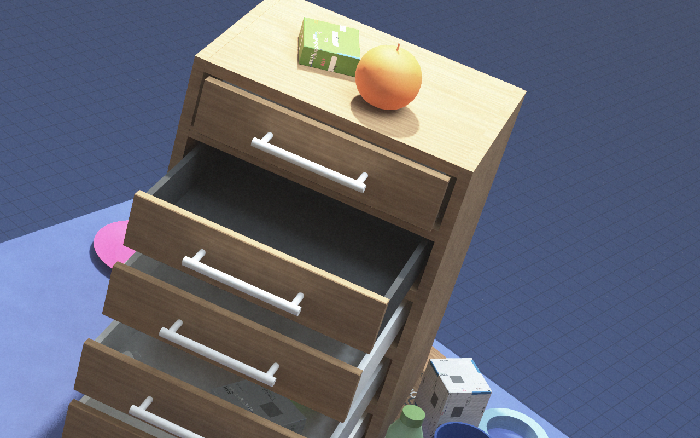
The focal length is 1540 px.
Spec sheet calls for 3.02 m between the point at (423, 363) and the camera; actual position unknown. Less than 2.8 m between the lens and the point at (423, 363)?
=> yes
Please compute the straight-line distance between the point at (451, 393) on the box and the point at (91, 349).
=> 0.49 m
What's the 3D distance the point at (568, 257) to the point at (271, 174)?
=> 2.49 m
